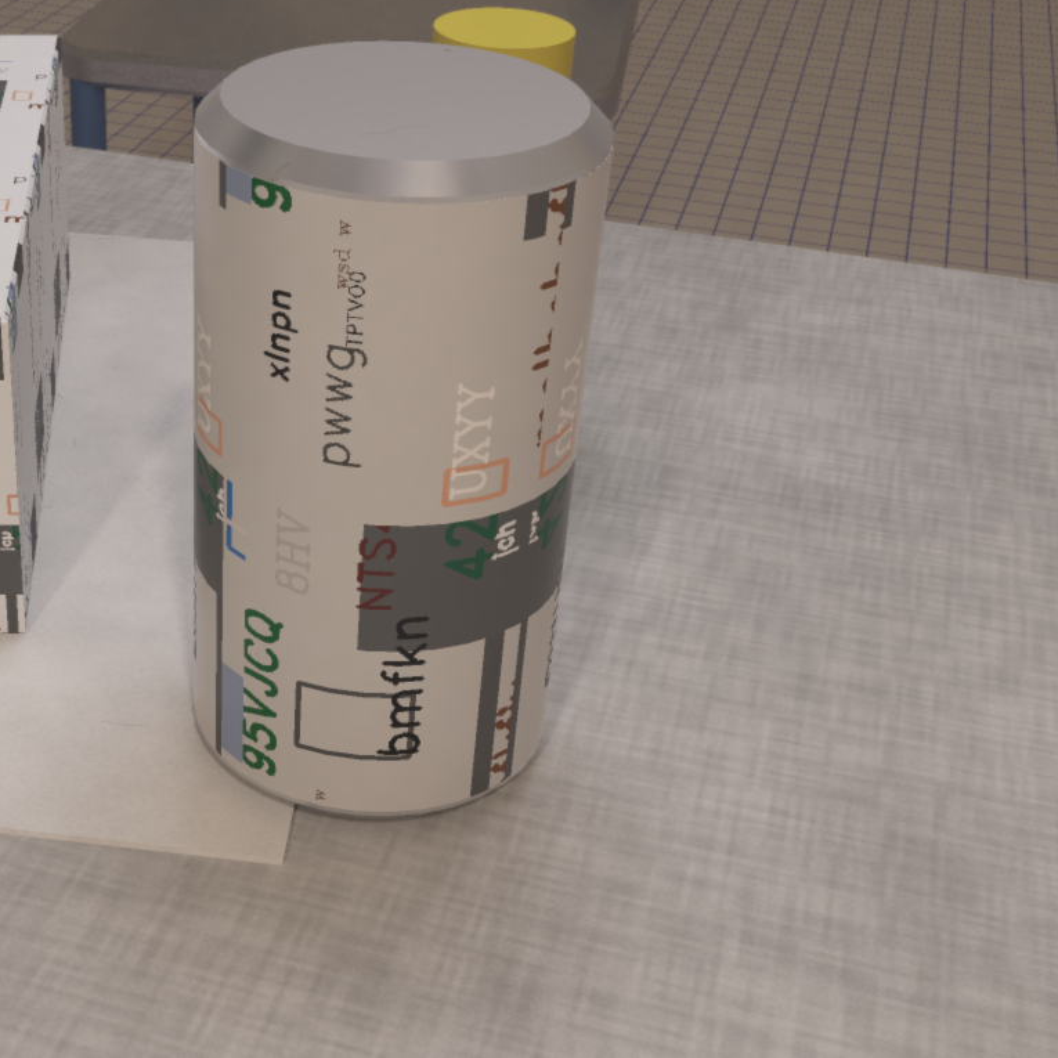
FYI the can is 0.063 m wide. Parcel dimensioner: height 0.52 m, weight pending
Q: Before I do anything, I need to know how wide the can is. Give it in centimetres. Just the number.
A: 6.3
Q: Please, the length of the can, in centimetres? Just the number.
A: 13.2
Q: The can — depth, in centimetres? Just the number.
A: 28.6
